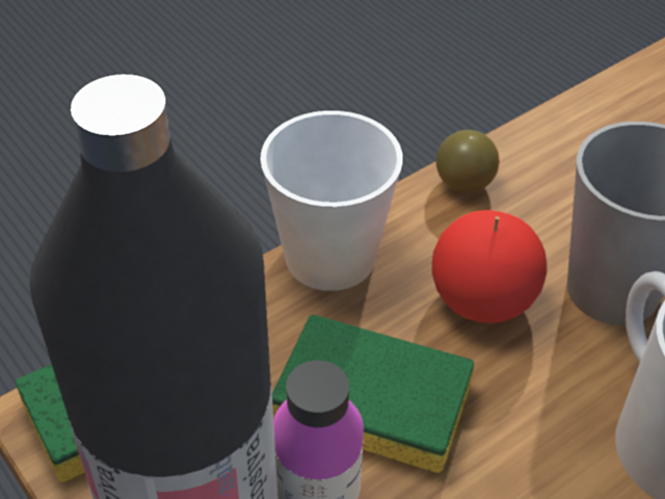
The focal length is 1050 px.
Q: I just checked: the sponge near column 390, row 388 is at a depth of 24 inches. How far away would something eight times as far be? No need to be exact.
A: 192 inches
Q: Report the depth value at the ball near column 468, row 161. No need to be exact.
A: 29 inches
